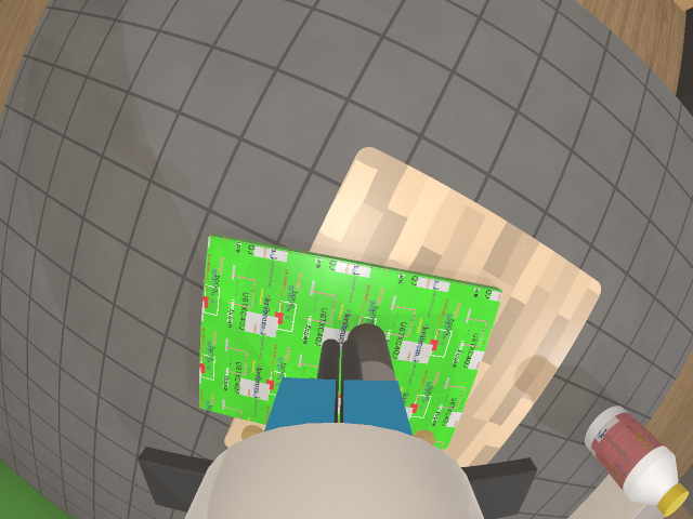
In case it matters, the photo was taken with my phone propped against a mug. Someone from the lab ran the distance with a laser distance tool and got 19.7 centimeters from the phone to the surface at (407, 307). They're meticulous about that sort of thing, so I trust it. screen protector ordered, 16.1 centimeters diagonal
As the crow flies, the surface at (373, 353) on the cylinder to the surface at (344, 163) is 10.4 centimeters.
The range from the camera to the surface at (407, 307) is 19.7 centimeters.
